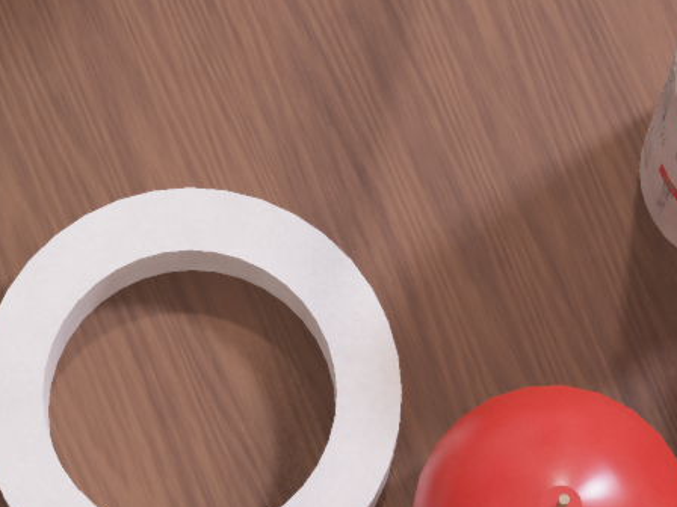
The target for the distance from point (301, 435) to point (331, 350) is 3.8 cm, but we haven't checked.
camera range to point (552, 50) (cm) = 101.6
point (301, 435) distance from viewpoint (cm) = 99.1
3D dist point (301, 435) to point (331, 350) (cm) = 3.1
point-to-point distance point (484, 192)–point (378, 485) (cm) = 9.2
